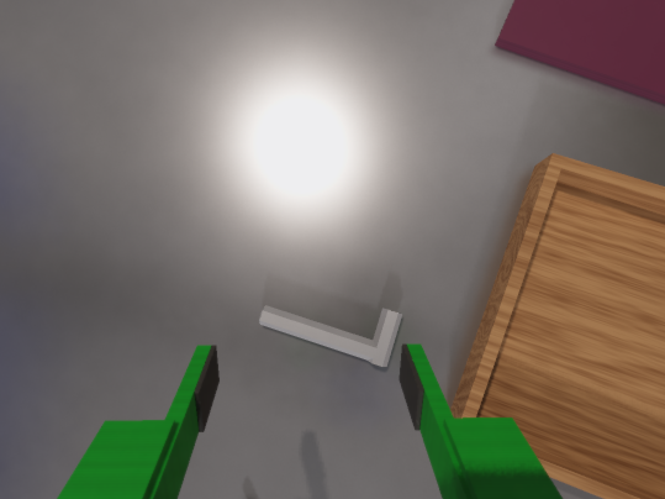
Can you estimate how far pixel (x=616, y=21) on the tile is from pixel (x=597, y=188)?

8.2 cm

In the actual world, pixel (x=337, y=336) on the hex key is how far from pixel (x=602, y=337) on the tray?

12.1 cm

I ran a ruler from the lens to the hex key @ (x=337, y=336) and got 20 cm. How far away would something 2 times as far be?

40 cm

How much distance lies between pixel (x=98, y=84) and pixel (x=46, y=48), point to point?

3.9 cm

